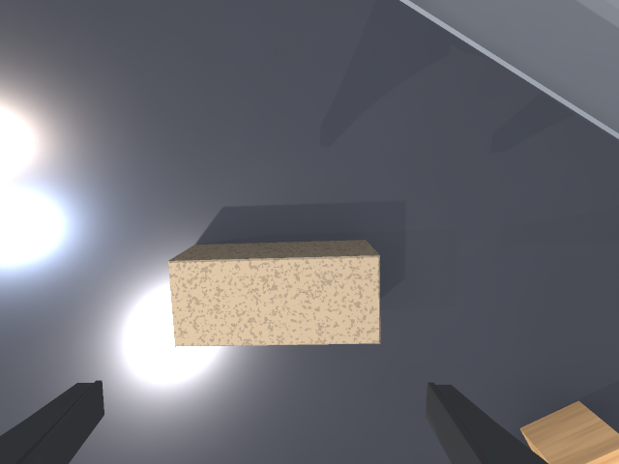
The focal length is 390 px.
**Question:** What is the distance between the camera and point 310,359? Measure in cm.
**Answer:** About 24 centimeters.

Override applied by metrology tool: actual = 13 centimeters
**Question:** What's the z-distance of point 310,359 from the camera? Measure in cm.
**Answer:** 13 centimeters.

